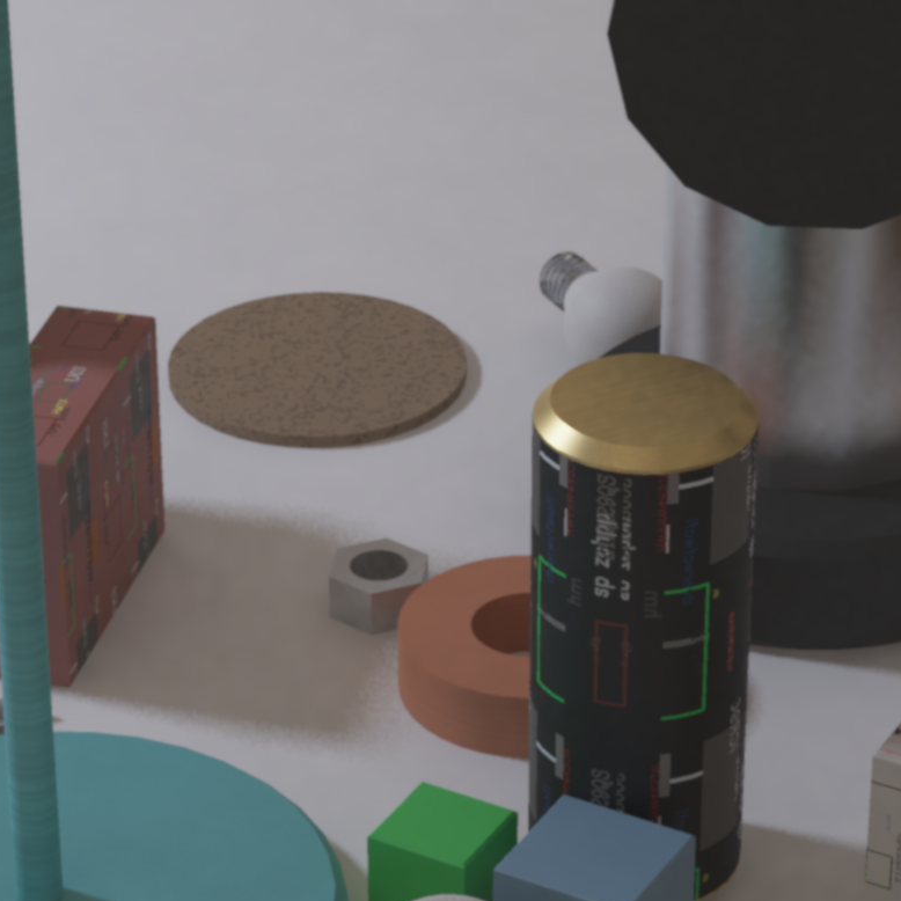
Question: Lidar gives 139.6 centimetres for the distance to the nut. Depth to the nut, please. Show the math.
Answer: Depth ≈ 139.6 cm (as stated)
Answer: 139.6 cm
